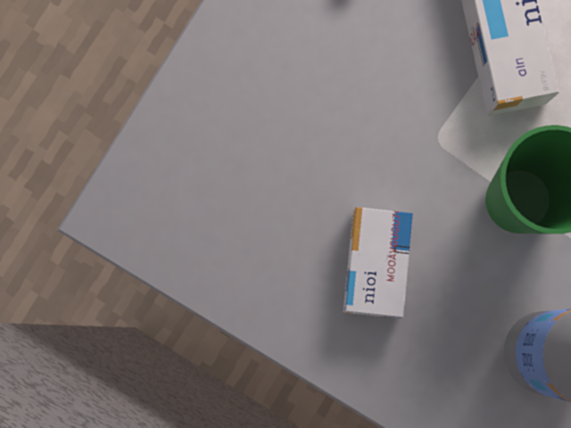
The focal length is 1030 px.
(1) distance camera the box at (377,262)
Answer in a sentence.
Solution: The box at (377,262) sits about 72.2 cm away.
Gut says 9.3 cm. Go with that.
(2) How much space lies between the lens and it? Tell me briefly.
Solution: Roughly 72.2 cm from the viewpoint.
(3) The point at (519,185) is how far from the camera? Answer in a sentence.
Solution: Its depth is about 75.5 cm.
